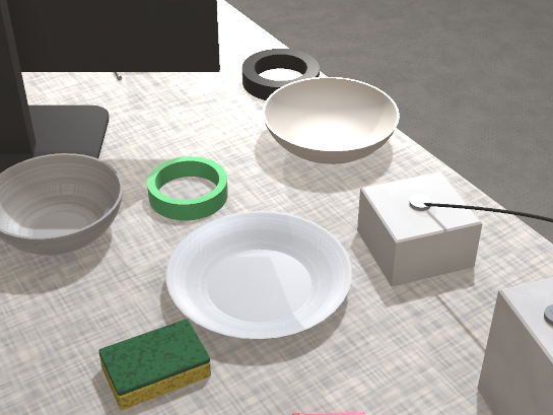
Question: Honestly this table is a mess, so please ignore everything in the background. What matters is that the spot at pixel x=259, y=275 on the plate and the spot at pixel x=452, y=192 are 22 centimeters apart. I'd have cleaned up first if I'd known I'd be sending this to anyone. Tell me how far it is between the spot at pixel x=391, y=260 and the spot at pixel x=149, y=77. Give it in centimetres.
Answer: roughly 50.8 centimeters

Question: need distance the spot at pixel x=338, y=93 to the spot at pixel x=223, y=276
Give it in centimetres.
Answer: roughly 34.4 centimeters

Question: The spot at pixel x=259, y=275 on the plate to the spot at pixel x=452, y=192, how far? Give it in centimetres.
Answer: 22 centimeters

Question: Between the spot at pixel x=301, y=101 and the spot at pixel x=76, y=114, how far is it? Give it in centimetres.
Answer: roughly 29.1 centimeters

